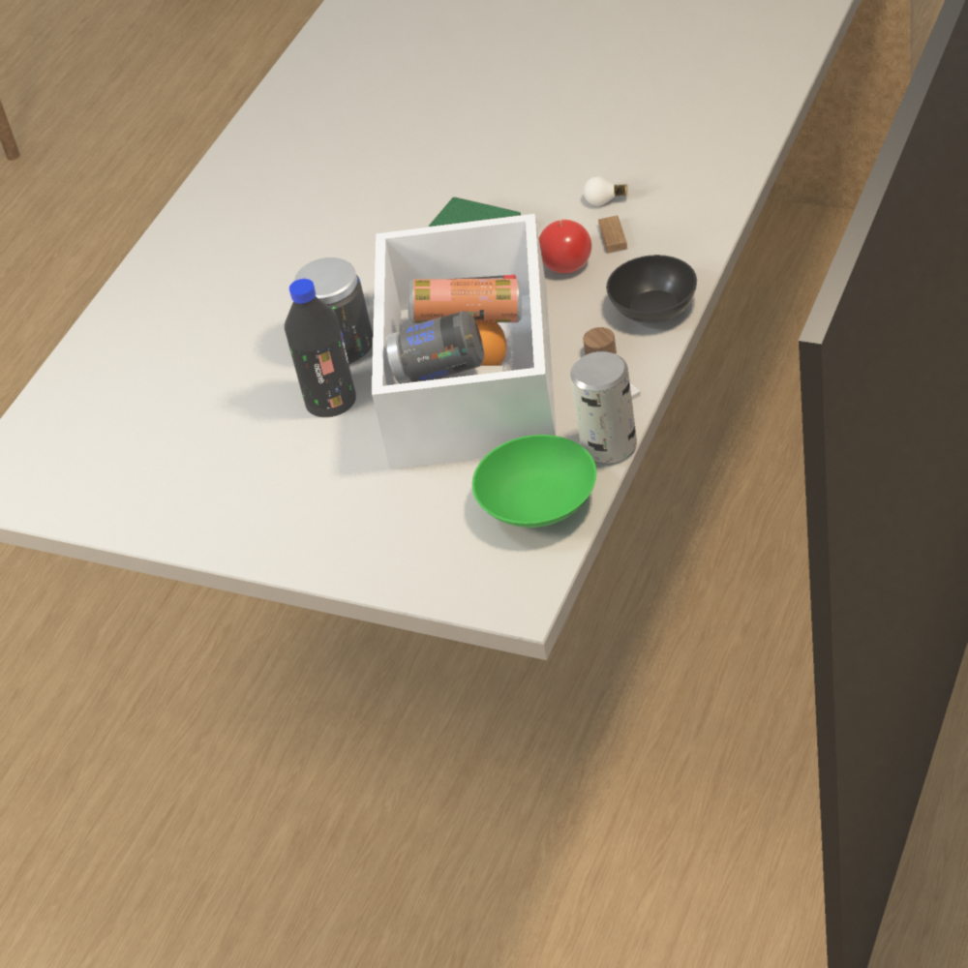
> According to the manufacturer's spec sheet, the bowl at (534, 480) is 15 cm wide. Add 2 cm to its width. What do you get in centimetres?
17
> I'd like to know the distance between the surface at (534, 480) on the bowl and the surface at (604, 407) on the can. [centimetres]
14
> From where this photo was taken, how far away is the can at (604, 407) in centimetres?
250
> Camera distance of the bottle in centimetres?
263
